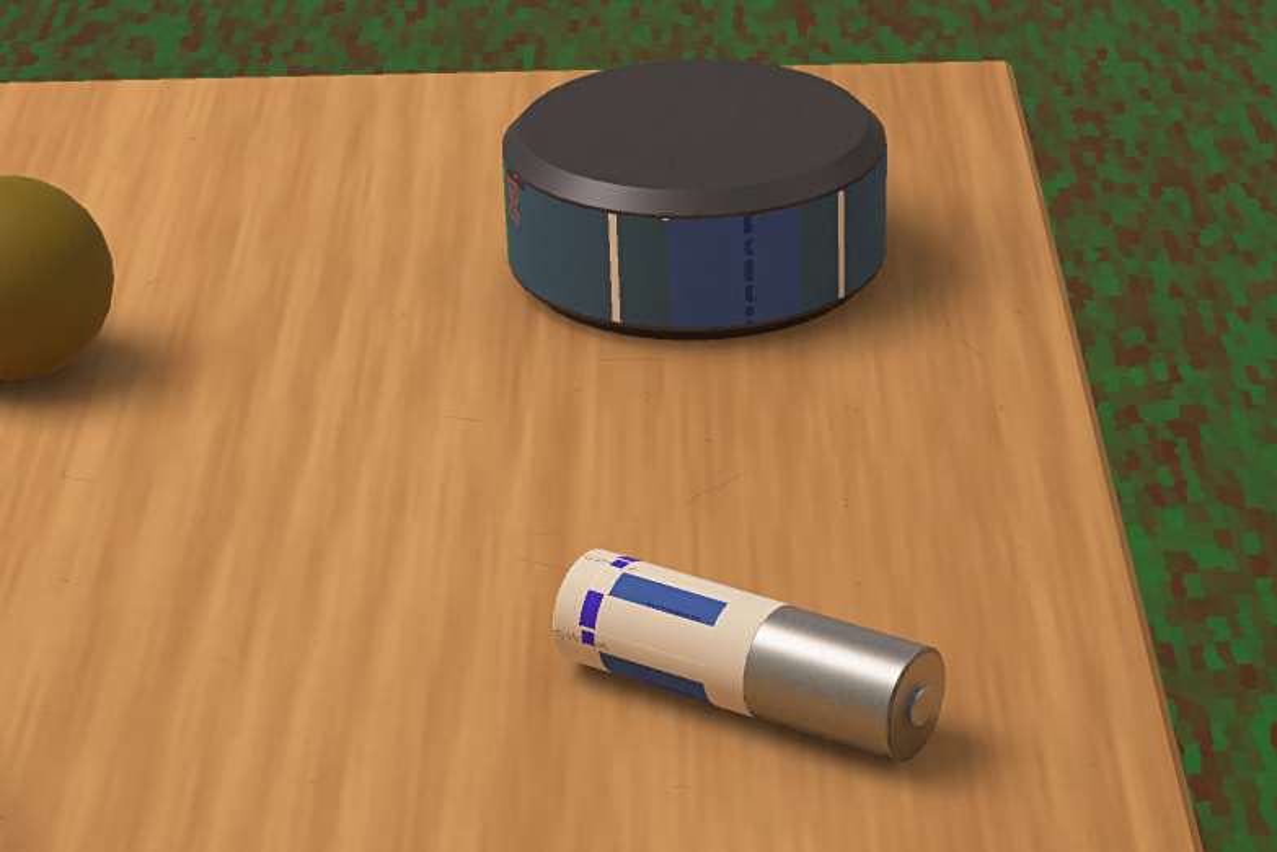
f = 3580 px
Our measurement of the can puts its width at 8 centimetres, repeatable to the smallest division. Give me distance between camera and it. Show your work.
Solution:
Physical size = 8.0 cm (as stated)
Edges: (504, 199), (886, 199)
Size in the image = 886 - 504 = 382 px
Distance = focal length * physical size / size in the image = 3580 * 8.0 / 382 = 75.0 cm
